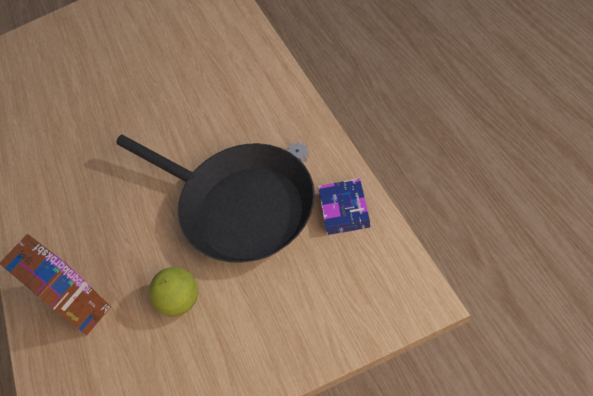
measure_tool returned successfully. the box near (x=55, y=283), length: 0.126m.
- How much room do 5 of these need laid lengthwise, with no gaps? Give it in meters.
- 0.63m.
